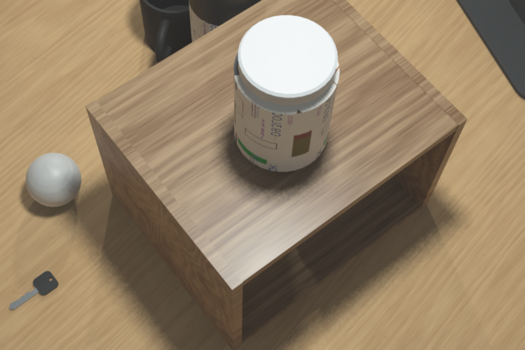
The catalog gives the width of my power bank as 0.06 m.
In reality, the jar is 0.08 m wide.
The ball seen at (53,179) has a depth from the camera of 0.85 m.
